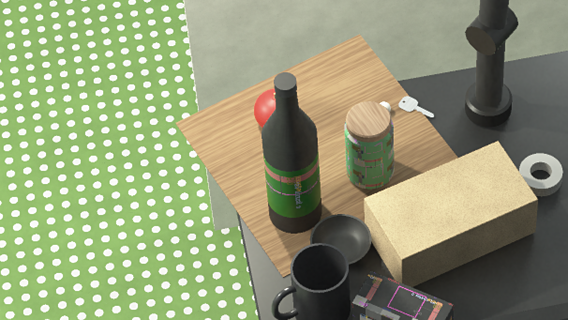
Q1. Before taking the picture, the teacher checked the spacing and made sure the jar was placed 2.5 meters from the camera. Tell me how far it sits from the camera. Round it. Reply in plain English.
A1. The depth is 2.5 meters.

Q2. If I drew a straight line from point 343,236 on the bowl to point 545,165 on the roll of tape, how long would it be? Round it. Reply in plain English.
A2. Straight line: 0.3 meters.

